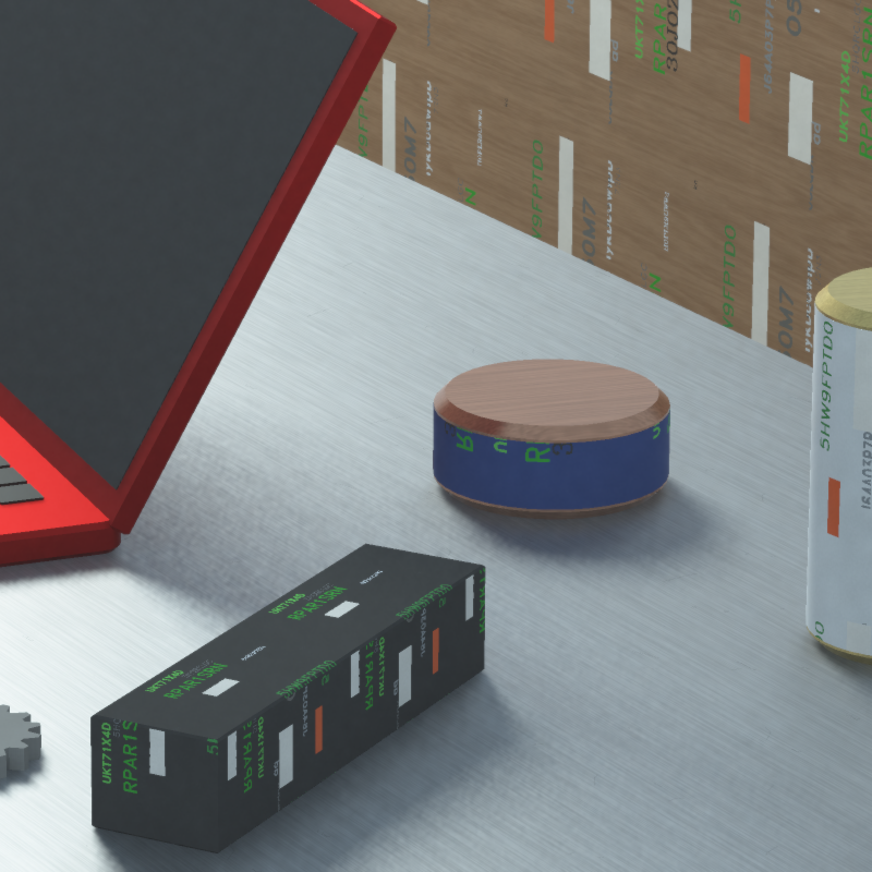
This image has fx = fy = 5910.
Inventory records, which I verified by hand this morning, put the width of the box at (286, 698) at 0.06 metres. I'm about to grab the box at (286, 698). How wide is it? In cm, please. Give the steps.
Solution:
True size ≈ 6.0 cm (as stated)
Answer: 6.0 cm
